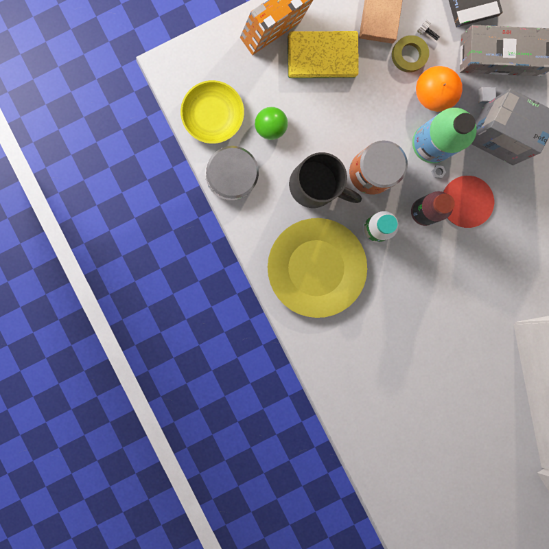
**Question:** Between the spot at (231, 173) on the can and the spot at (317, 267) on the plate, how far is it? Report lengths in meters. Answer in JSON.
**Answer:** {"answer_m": 0.21}

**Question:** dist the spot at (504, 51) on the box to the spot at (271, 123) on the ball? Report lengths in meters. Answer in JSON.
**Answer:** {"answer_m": 0.38}

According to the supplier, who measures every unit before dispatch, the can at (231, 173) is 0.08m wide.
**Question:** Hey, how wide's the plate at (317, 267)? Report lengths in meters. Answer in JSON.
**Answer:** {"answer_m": 0.15}

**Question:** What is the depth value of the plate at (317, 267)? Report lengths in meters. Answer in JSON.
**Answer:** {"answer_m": 2.18}

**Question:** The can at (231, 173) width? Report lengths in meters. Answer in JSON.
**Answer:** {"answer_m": 0.08}

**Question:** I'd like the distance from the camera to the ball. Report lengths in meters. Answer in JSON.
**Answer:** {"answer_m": 2.14}

